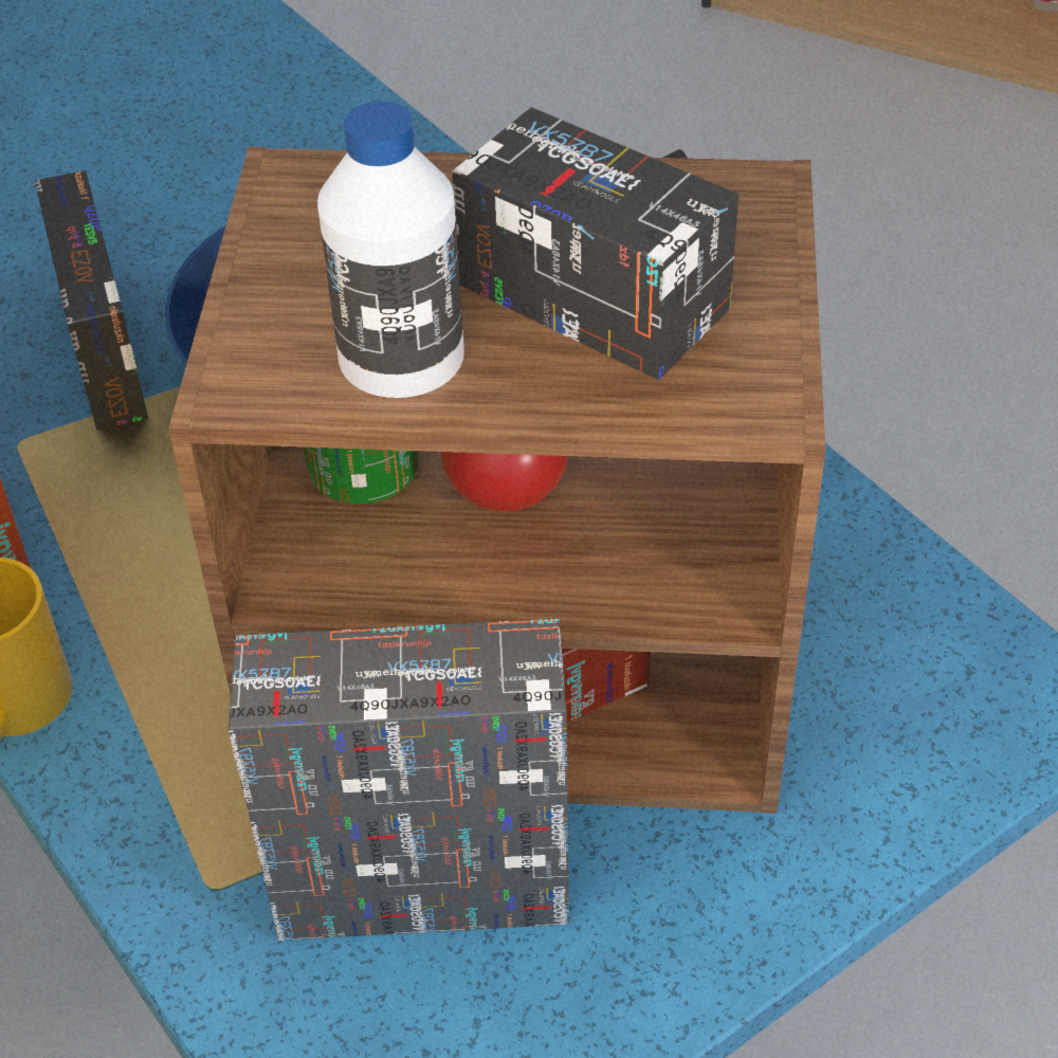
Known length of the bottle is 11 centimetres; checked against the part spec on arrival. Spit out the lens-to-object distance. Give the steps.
Physical size = 11.0 cm (given)
Edges: (373, 101), (409, 395)
Size in the image = sqrt((409 - 373)**2 + (395 - 101)**2) = 296 px
Focal length ~ 1860 px
Depth = focal length * physical size / size in the image = 1860 * 11.0 / 296 = 69.1 cm
